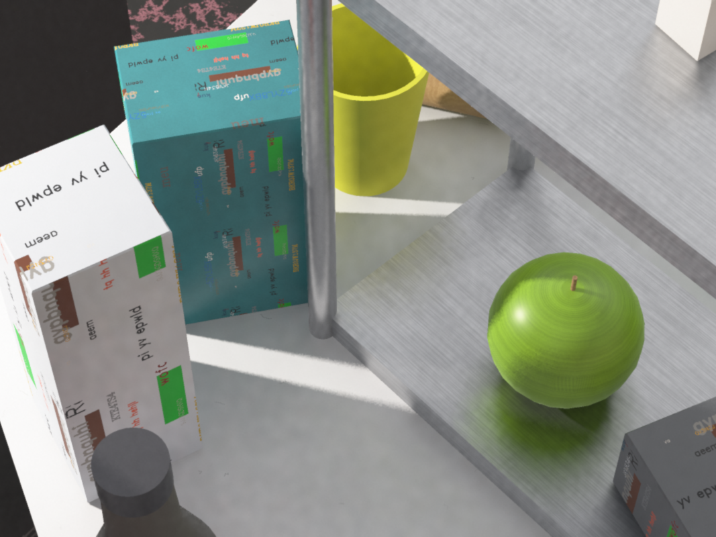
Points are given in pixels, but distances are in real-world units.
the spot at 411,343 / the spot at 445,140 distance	16 cm.
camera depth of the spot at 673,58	70 cm.
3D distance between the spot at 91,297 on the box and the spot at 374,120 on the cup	24 cm.
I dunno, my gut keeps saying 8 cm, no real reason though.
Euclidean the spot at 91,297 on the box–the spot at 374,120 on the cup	24 cm.
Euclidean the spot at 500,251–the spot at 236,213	17 cm.
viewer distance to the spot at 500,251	98 cm.
